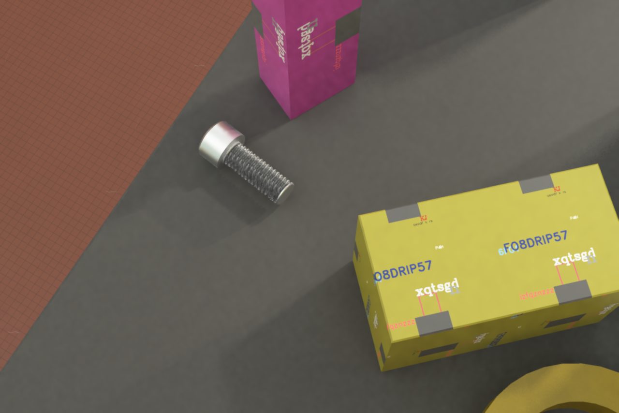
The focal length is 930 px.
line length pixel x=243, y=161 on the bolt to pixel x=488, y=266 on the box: 6.3 inches
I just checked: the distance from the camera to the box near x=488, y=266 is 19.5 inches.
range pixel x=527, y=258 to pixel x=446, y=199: 2.1 inches
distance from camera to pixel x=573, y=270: 19.5 inches
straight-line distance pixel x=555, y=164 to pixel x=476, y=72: 3.3 inches
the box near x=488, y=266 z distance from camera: 19.5 inches
